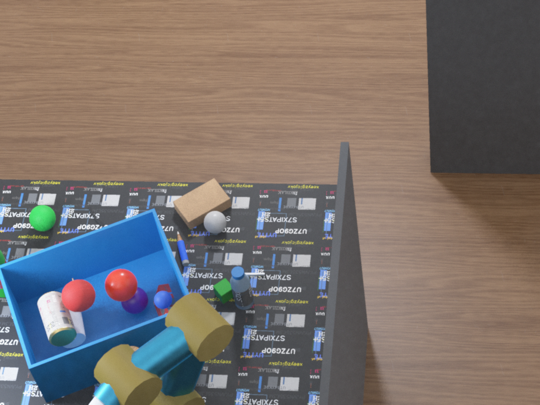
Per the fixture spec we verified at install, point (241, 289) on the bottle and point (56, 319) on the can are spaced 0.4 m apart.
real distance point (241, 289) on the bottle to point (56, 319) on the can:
0.4 m
